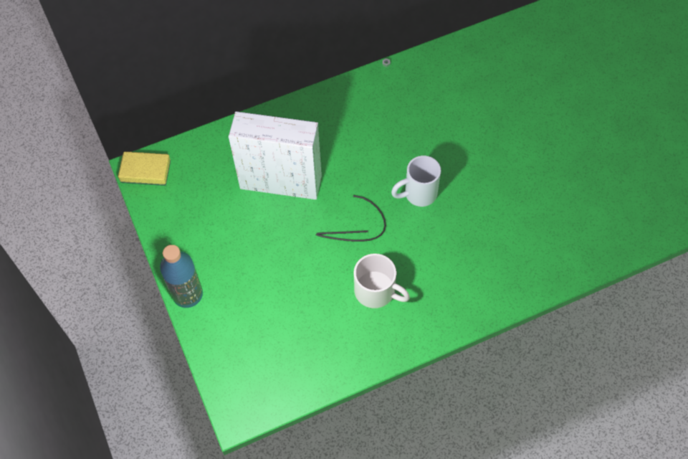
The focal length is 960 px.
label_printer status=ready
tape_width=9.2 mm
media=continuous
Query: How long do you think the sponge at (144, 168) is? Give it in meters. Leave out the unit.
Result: 0.1
